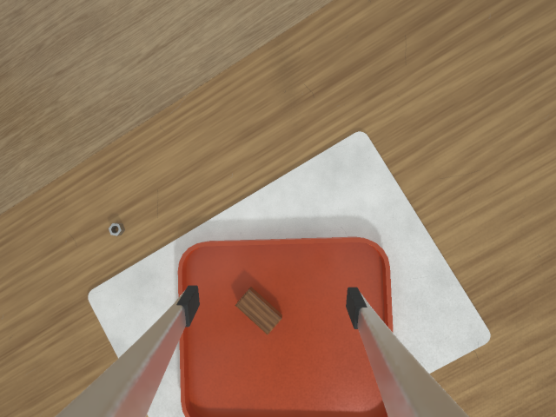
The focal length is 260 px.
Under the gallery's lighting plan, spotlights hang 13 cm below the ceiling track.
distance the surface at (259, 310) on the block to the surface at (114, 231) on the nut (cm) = 18
